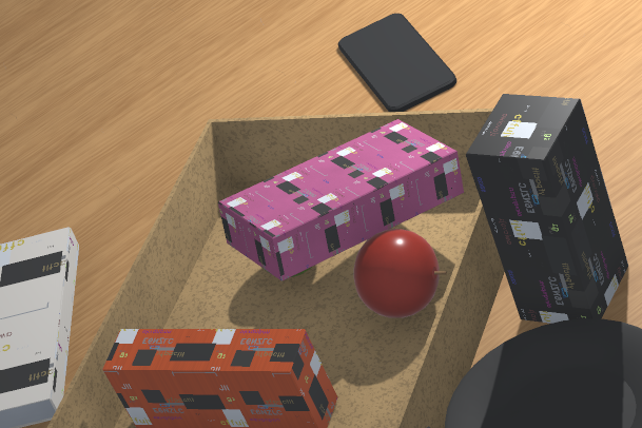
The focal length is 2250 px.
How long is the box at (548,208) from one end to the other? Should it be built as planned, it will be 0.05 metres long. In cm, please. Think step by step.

Distance: about 177.8 cm
Edges: (514, 95), (578, 318)
Apparent size = sqrt((578 - 514)^2 + (318 - 95)^2) = 232 px
Actual size = distance * apparent size / focal length = 177.8 * 232 / 2250 = 18.3 cm
